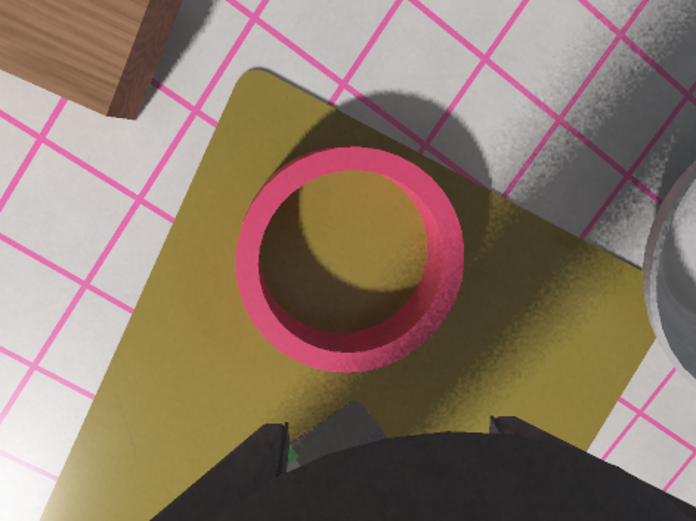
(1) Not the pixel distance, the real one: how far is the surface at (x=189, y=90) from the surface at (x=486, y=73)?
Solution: 12.6 cm
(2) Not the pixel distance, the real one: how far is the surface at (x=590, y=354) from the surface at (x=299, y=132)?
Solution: 17.9 cm
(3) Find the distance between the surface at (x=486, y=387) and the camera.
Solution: 26.9 cm
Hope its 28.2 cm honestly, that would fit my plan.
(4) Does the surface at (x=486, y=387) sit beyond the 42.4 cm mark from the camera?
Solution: no
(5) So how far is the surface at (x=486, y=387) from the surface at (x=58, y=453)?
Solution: 20.4 cm
